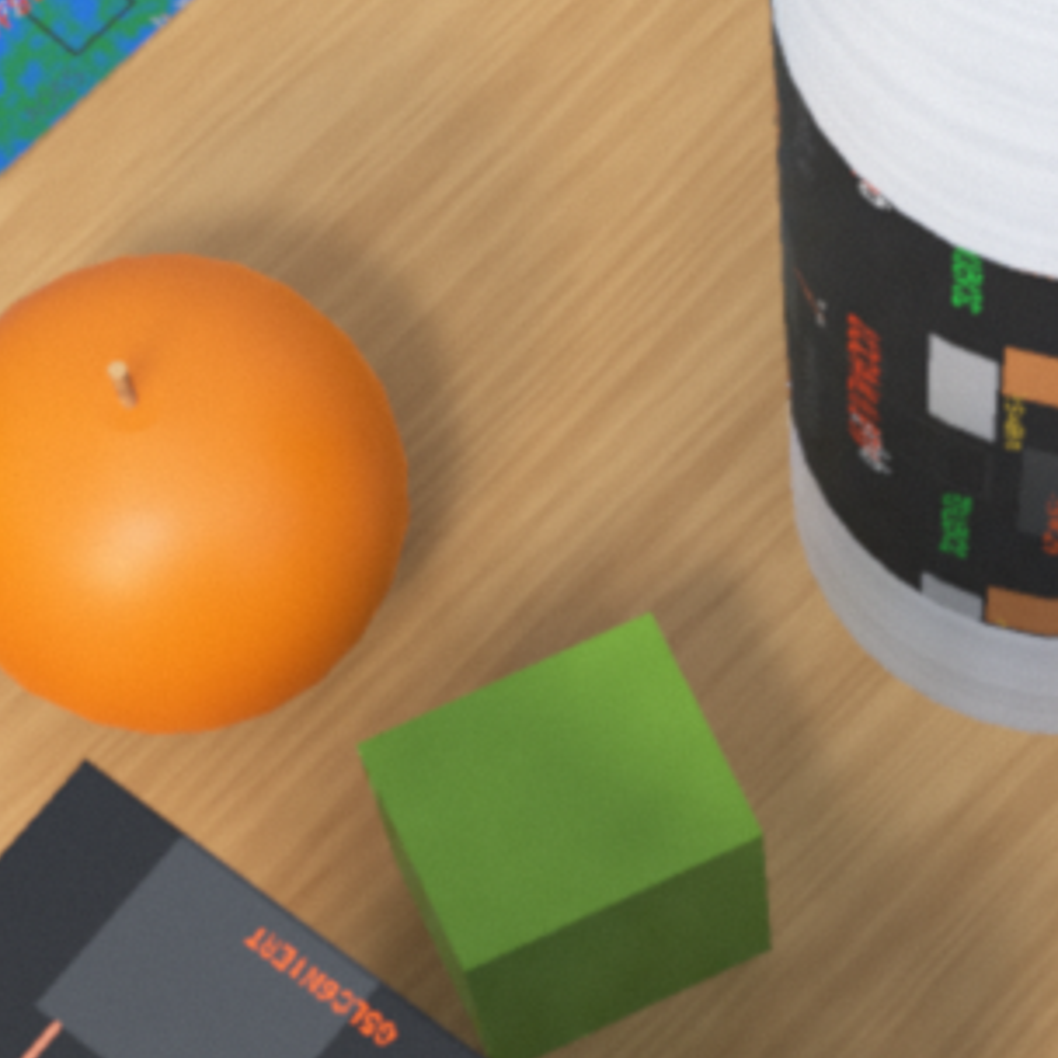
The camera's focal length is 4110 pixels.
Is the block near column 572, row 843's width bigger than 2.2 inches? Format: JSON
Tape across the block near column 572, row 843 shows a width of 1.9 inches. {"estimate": false}
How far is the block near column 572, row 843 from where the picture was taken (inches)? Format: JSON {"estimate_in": 23.1}
